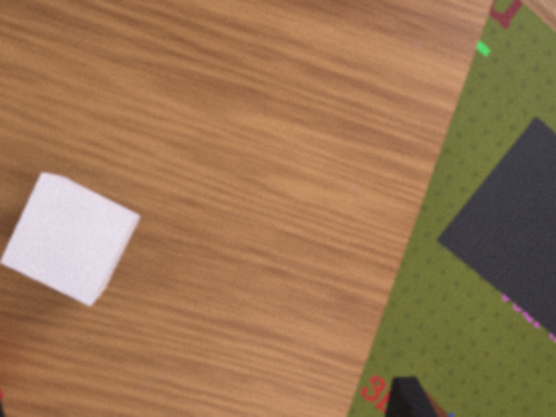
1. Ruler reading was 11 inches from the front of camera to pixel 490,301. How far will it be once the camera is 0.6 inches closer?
10.4 inches
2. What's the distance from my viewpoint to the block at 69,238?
About 8 inches
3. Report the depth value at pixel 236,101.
About 10 inches
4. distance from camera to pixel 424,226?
About 10.7 inches
